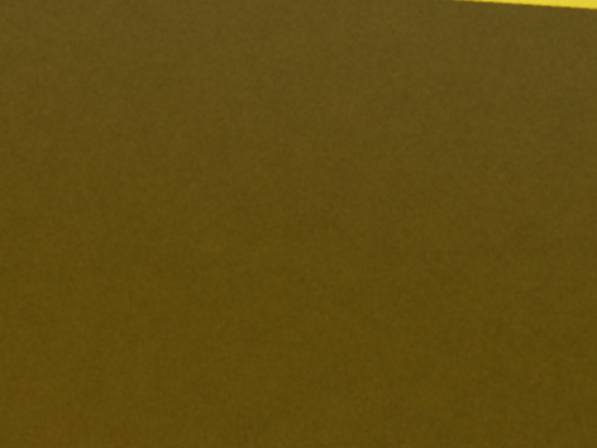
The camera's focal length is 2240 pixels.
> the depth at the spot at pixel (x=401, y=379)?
It's 510mm away.
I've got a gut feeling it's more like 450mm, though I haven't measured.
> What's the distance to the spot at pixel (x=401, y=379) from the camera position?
About 510mm.
